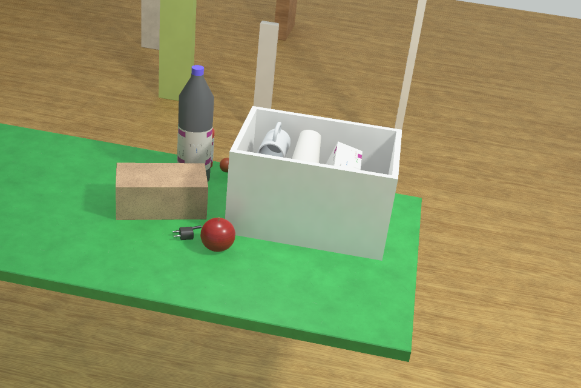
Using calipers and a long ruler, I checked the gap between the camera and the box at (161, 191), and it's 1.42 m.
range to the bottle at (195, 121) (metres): 1.5
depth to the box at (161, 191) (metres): 1.42
